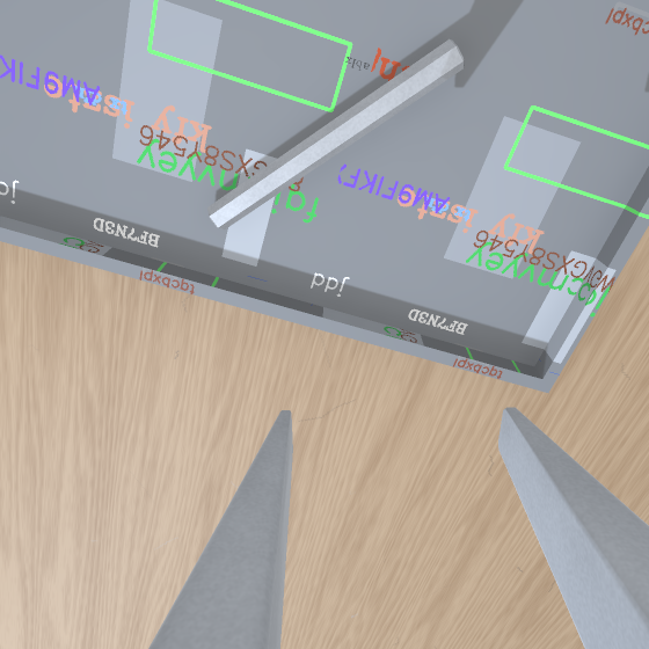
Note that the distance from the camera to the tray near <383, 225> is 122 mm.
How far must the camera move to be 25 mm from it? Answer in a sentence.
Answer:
Going by the figure you gave, it's 97 mm.
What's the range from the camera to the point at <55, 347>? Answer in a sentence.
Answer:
It's 141 mm away.
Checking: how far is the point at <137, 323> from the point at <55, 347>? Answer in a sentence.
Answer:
It comes to 24 mm.
